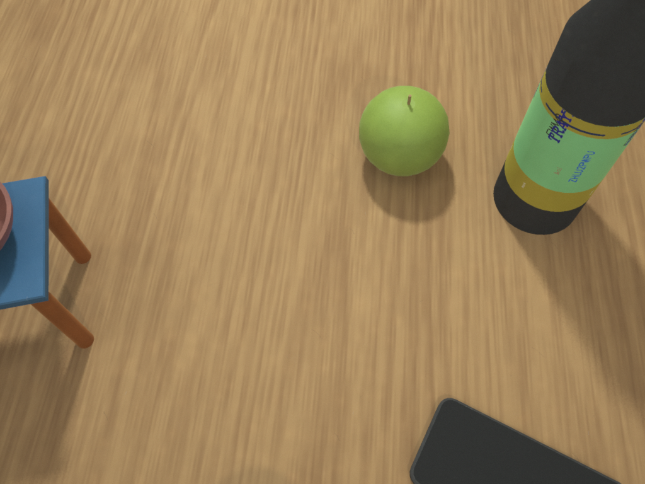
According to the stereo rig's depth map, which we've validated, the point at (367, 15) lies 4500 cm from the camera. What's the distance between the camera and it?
About 66.5 cm, going by the photo. Is 4500 cm a typo?
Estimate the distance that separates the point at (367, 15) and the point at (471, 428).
Close to 44.4 cm.
